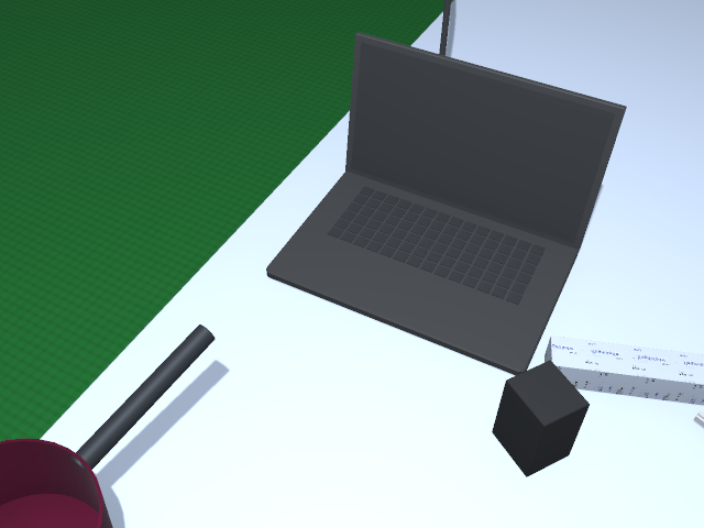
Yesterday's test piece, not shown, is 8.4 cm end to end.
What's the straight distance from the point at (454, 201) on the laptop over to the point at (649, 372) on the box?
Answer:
34.9 cm.
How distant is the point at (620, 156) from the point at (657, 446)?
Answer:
50.8 cm.
